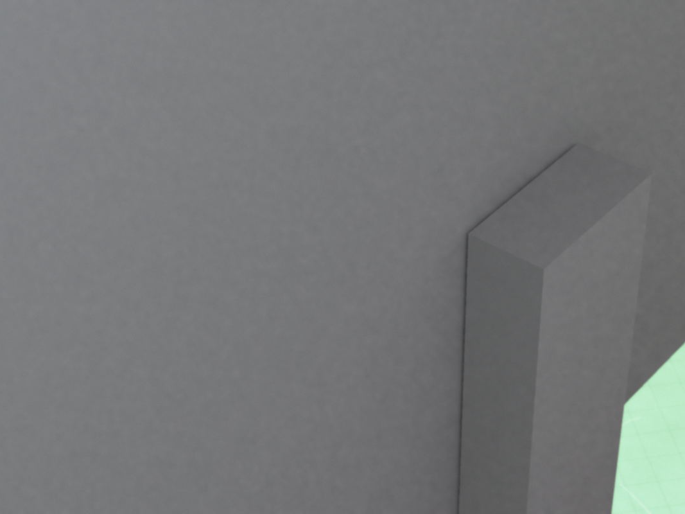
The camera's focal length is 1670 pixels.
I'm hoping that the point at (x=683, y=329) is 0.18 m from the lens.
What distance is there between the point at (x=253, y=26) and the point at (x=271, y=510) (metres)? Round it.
About 0.14 m.
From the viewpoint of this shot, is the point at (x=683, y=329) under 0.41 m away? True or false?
False.
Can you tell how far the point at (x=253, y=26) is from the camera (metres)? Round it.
About 0.35 m.
